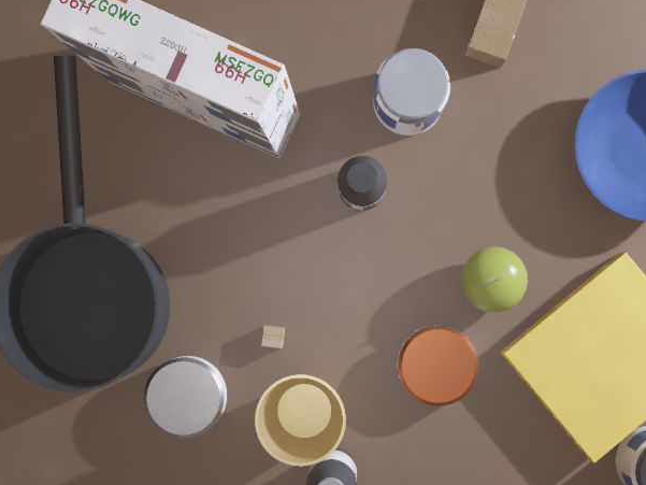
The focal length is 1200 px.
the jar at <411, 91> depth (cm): 118.7
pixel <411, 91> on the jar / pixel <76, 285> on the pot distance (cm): 41.9
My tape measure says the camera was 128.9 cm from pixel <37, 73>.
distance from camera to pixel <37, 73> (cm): 128.9
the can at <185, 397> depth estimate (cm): 123.7
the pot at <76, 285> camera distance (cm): 127.5
